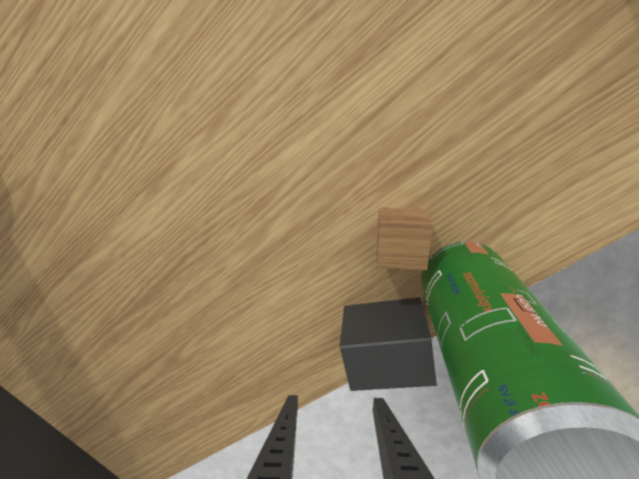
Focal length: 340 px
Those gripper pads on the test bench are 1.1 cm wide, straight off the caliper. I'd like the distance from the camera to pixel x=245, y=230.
~23.5 cm
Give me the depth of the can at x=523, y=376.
~11.1 cm
